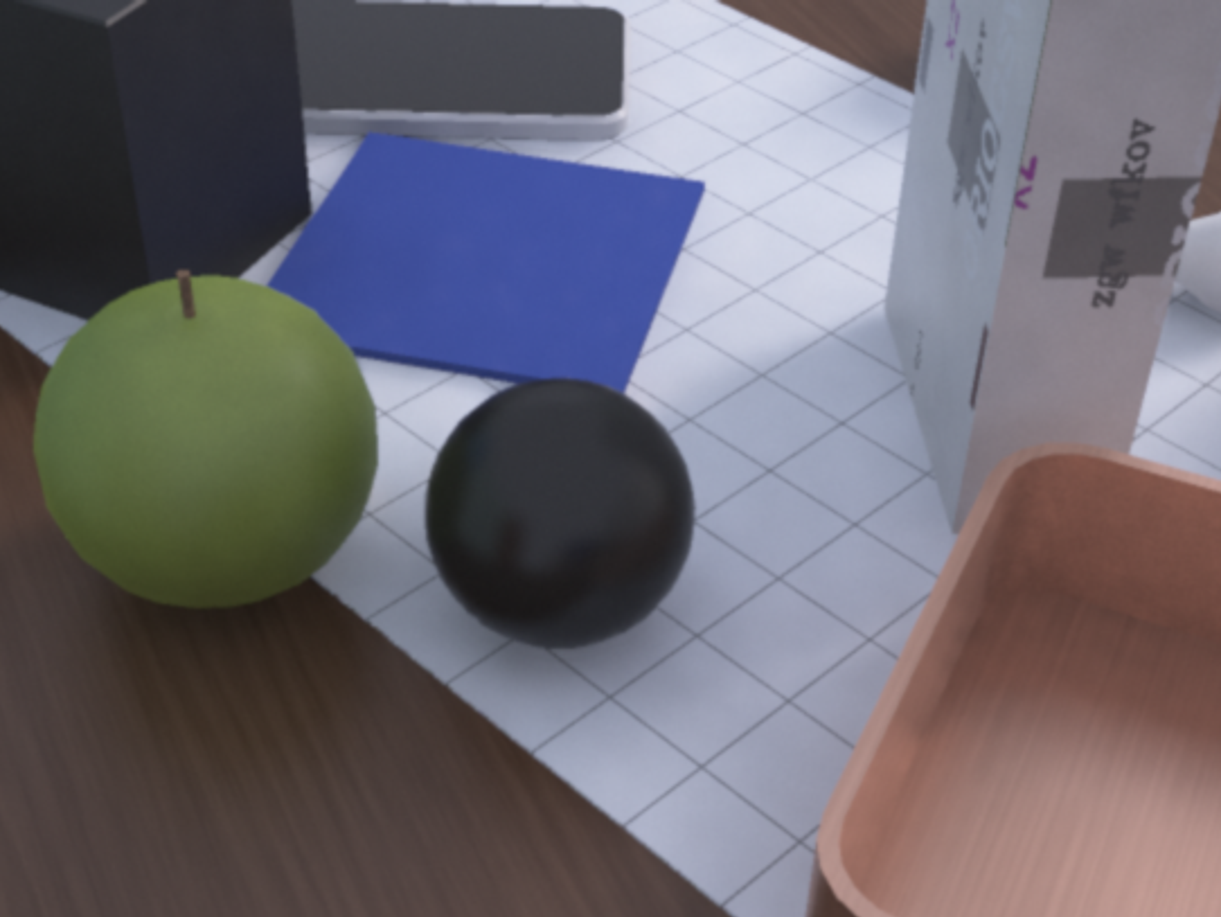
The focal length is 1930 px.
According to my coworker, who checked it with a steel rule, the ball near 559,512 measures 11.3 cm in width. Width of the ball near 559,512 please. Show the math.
Actual size = 11.3 cm, as given
Answer: 11.3 cm
